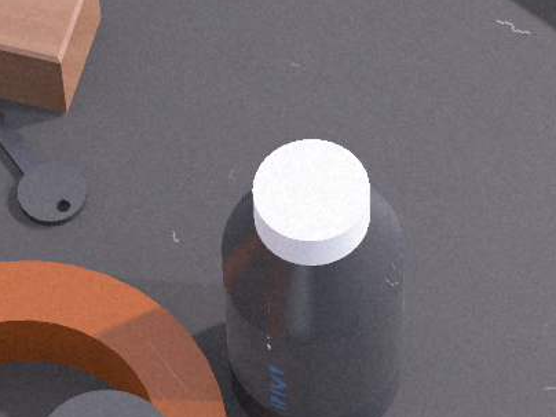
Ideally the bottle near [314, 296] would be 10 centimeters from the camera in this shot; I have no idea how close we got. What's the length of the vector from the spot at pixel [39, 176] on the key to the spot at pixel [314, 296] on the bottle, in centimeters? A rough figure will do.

about 13 centimeters

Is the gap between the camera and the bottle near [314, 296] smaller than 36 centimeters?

no

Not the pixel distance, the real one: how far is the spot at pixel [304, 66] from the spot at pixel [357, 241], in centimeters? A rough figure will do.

about 14 centimeters

